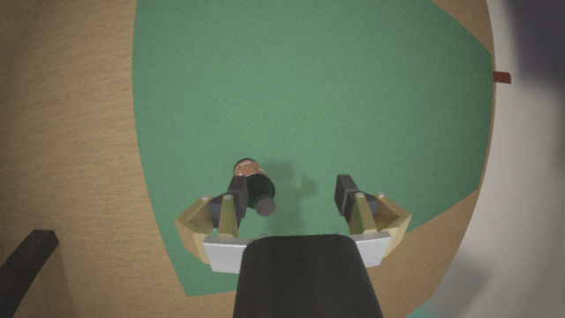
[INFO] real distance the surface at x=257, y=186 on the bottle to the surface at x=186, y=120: 19.5cm
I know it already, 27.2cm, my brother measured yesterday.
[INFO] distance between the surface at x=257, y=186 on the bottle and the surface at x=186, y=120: 27.2cm
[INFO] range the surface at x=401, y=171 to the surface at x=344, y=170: 34cm
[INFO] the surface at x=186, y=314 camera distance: 181.9cm
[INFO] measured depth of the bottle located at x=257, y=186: 43.4cm
